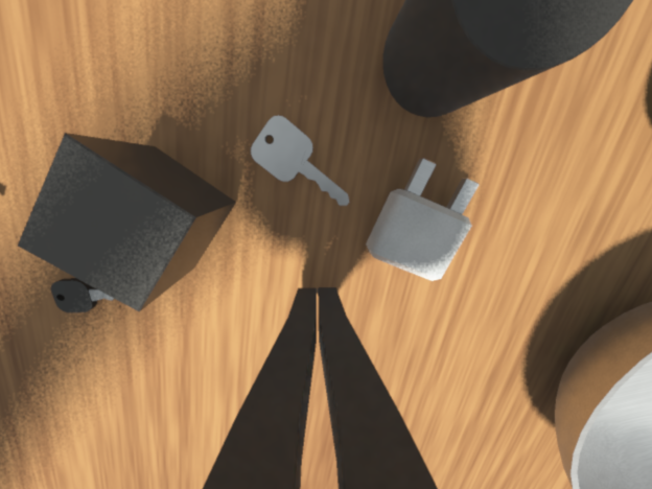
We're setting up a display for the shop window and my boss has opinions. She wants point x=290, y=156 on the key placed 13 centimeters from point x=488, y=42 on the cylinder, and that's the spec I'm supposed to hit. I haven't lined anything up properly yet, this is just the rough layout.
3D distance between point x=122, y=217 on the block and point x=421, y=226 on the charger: 10.9 centimeters
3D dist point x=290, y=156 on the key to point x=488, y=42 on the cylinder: 7.5 centimeters
